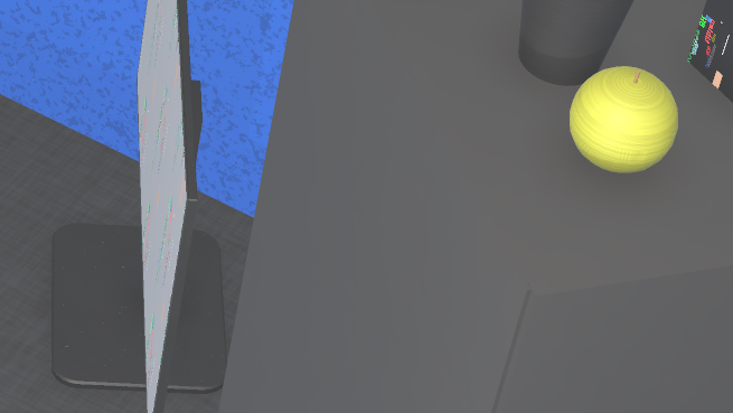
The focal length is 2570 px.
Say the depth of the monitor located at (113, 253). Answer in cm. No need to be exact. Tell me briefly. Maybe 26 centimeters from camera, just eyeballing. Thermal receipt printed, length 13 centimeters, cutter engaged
Looks like 257 centimeters.
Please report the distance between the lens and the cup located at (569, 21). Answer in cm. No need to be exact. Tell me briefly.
Somewhere near 184 centimeters.
